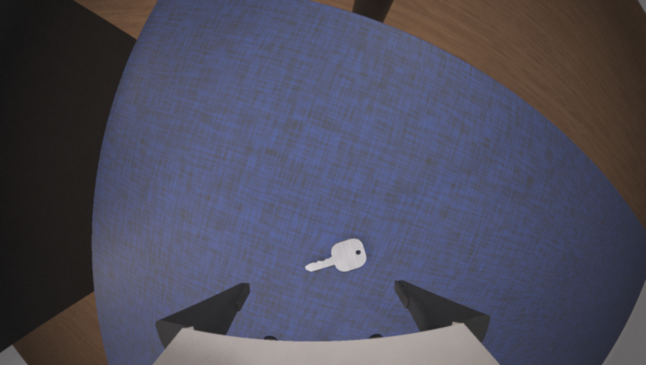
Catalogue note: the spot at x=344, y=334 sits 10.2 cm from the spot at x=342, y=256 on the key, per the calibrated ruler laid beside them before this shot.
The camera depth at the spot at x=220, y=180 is 22.8 cm.
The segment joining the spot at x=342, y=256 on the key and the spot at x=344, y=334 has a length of 10.2 cm.
